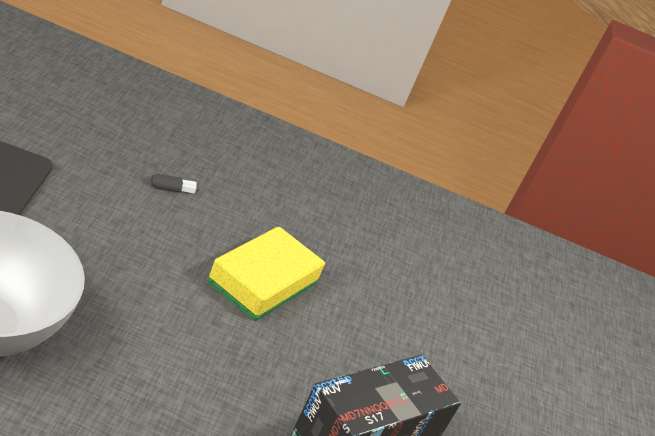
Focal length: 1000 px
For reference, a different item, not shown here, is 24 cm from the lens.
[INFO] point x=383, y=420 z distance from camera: 78.6 cm
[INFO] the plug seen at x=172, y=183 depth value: 103.4 cm
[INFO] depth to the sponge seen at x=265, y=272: 94.1 cm
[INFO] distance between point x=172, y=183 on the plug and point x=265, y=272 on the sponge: 16.3 cm
